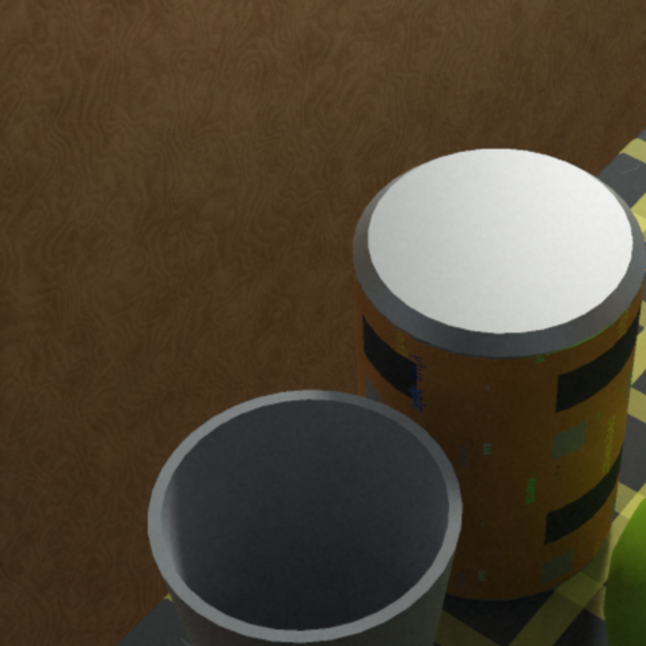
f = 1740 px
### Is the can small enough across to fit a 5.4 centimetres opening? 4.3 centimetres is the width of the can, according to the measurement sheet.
Yes.

